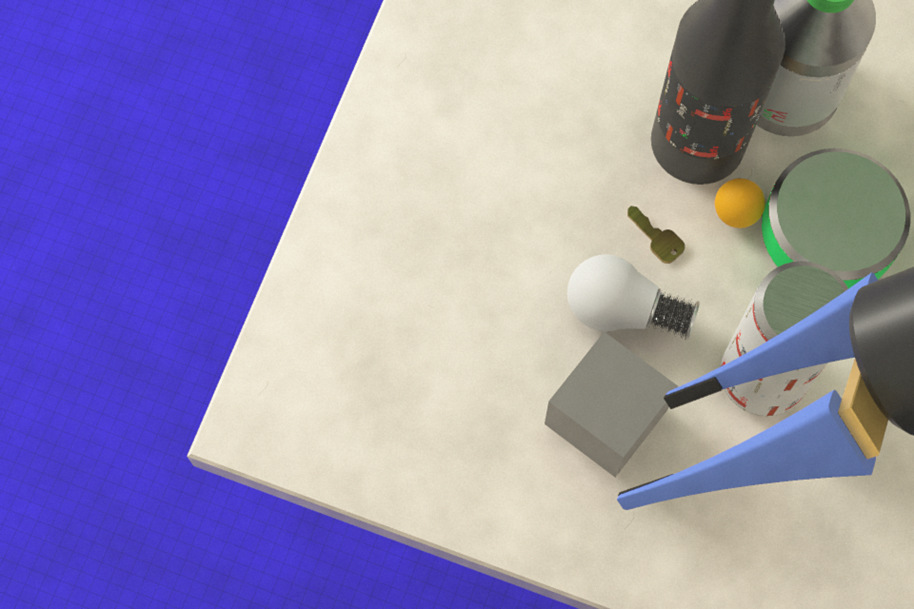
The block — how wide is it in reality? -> 5.5 centimeters
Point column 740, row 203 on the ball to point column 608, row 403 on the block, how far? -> 15.8 centimeters
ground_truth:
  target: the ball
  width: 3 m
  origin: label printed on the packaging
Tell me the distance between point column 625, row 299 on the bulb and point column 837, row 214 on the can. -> 14.1 centimeters
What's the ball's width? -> It looks closer to 3 centimeters, so I'd double-check that 3 m.
